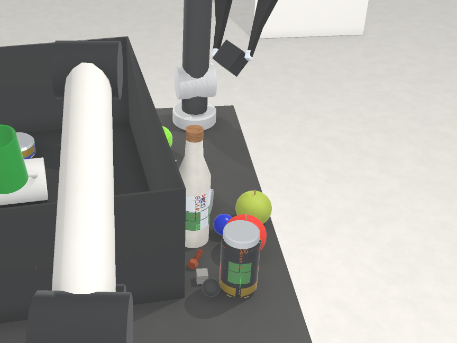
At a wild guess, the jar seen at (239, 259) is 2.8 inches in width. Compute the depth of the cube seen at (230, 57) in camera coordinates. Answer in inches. 45.1 inches
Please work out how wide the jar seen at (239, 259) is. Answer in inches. 2.4 inches
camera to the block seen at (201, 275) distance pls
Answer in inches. 43.5 inches
